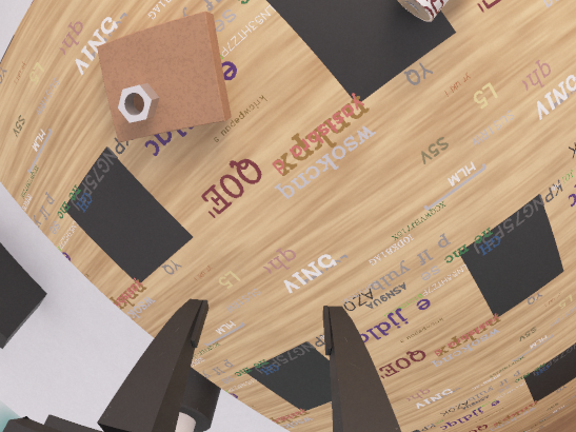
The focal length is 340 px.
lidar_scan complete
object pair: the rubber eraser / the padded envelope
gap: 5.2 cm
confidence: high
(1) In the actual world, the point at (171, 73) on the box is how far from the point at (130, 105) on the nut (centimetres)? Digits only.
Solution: 4
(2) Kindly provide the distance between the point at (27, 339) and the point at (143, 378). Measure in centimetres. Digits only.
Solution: 248.6
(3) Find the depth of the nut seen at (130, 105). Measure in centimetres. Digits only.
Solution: 22.4
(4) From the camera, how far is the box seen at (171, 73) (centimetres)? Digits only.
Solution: 21.8
